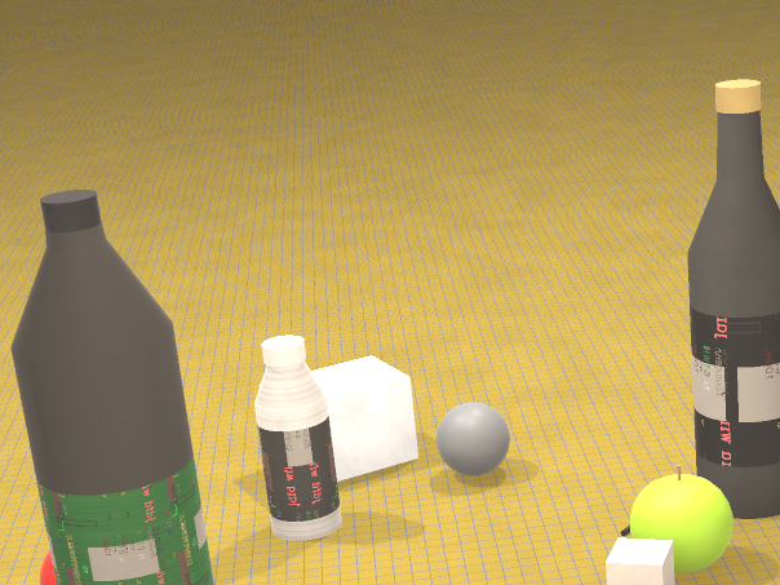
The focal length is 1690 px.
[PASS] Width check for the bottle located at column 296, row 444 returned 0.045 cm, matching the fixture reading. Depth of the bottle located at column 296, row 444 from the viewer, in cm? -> Roughly 119.1 cm.
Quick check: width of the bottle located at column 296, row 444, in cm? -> I think there's been a mix-up: it looks like 4.9 cm, not 0.045 cm.
